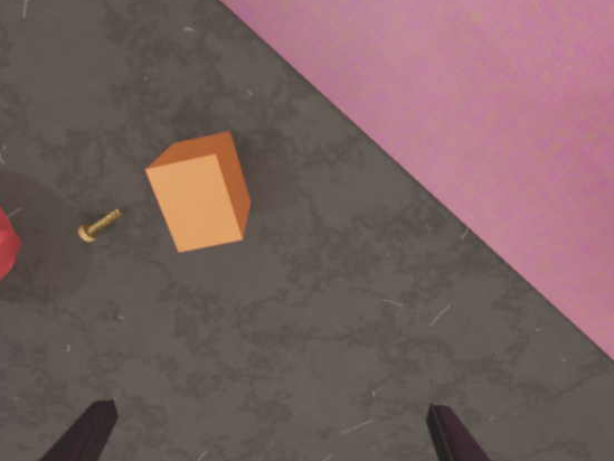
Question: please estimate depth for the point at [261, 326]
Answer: 0.293 m

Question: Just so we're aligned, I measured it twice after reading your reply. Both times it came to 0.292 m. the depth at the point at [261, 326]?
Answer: 0.292 m

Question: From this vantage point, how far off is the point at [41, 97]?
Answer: 0.208 m

